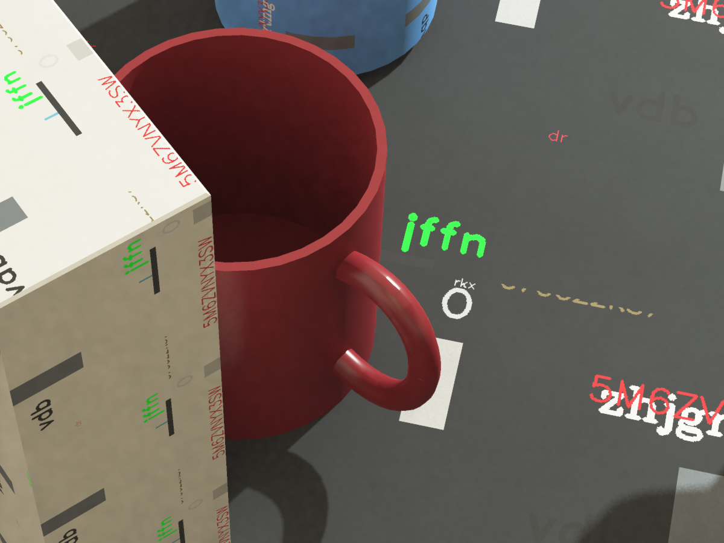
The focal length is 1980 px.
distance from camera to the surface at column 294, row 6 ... 70 centimeters.
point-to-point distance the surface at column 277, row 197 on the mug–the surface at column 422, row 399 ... 11 centimeters.
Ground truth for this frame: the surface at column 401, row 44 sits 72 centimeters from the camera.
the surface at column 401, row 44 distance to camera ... 72 centimeters.
